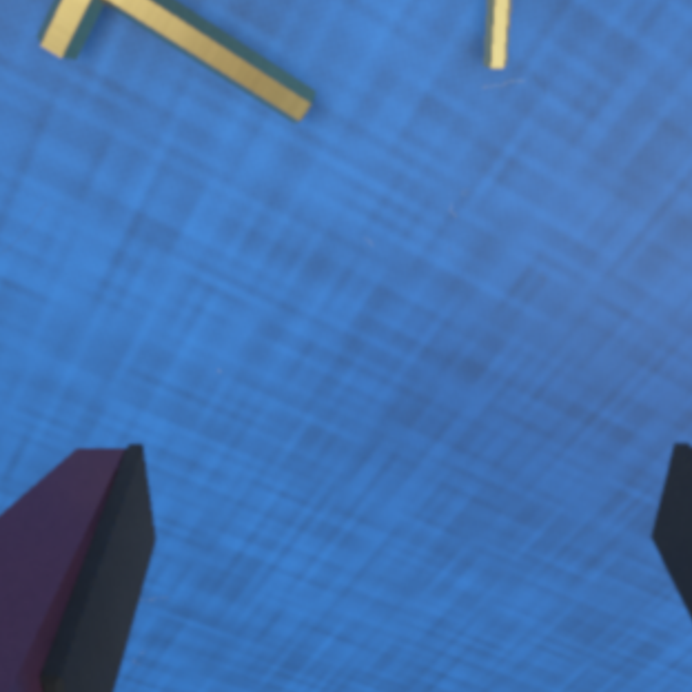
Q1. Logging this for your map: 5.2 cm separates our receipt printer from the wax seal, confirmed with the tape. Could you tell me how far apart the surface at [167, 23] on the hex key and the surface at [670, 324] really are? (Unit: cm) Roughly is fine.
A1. 13 cm

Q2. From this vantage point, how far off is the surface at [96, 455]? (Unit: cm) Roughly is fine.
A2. 9 cm

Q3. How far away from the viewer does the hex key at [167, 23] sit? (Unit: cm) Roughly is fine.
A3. 14 cm

